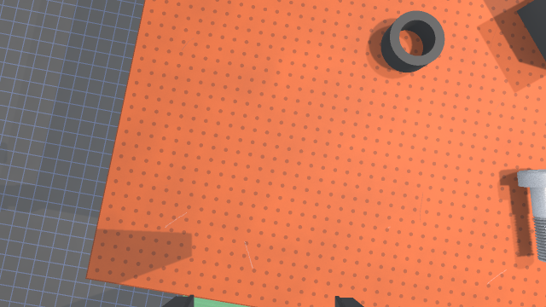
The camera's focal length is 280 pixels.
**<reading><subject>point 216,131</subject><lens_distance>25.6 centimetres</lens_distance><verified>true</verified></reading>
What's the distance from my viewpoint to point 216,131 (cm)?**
25.6 centimetres

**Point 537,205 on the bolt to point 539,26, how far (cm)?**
16.2 centimetres

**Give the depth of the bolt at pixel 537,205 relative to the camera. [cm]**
24.6 centimetres

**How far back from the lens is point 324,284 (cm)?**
25.4 centimetres

